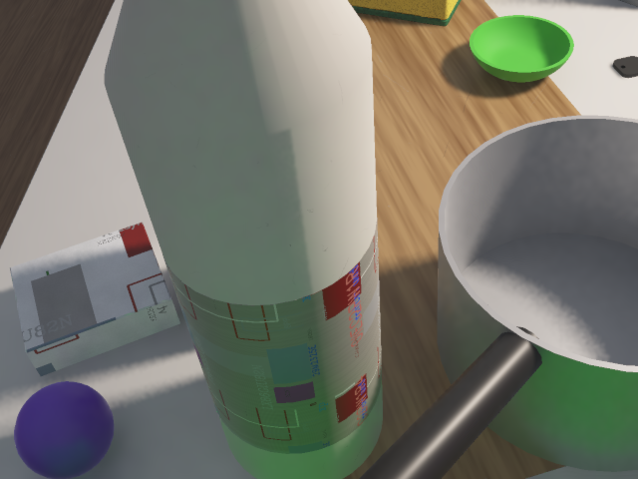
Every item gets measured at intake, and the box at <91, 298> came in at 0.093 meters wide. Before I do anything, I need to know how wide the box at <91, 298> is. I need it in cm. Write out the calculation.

Actual size ≈ 9.3 cm, as given
There's nothing to calculate: the width is 9.3 cm.
